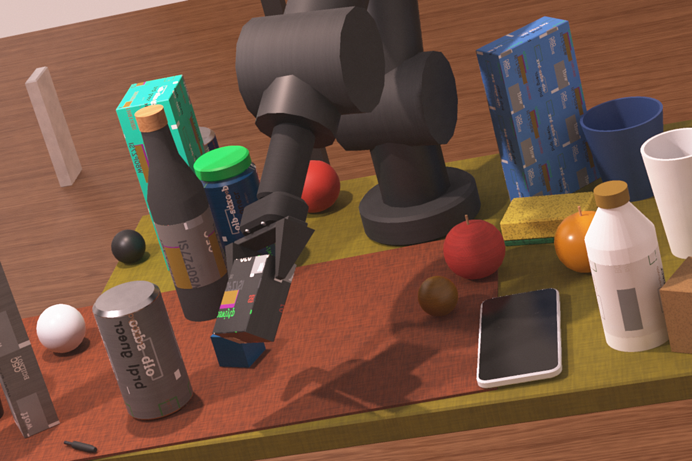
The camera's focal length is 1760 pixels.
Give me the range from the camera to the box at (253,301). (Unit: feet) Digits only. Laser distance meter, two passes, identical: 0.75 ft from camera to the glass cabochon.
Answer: 5.1
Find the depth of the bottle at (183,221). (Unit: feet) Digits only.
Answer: 5.9
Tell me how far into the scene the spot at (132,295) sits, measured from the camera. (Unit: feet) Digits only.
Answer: 5.4
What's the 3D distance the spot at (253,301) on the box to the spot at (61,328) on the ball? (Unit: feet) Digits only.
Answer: 1.2
